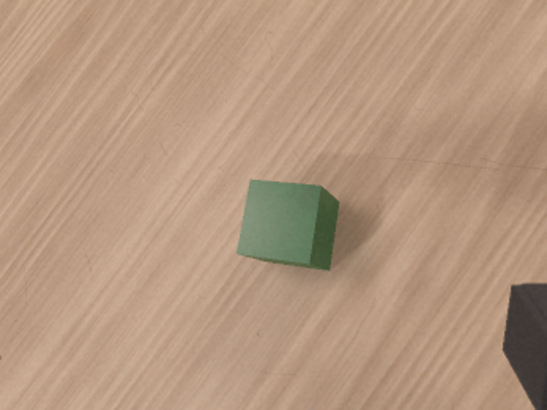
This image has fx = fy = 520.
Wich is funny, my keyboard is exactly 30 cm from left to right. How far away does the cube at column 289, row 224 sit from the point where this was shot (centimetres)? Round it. approximately 15 cm
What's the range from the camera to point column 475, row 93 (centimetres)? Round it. approximately 17 cm
